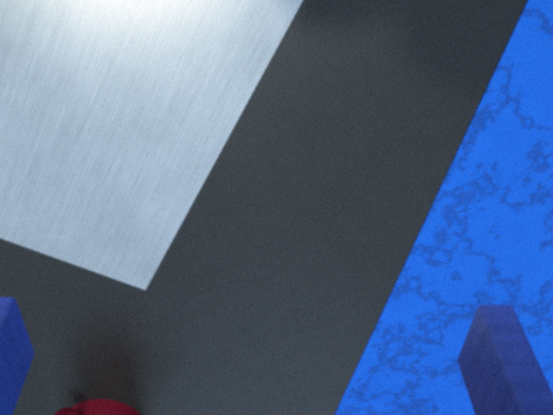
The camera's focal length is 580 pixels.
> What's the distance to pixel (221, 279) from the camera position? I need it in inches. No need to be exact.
approx. 19 inches
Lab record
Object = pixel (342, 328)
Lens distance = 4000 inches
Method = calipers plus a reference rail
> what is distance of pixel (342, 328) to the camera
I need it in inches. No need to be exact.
That 4000 inches doesn't fit this picture. I'd estimate 20 inches.
